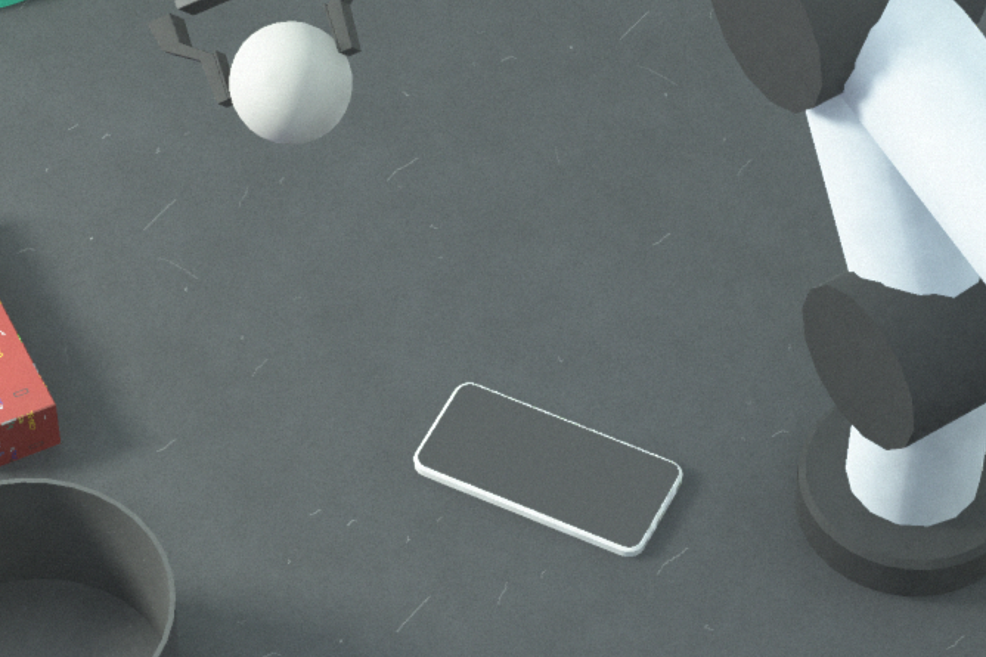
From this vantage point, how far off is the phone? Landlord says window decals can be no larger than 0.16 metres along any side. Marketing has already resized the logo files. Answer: 2.33 metres.
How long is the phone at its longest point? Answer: 0.15 metres.
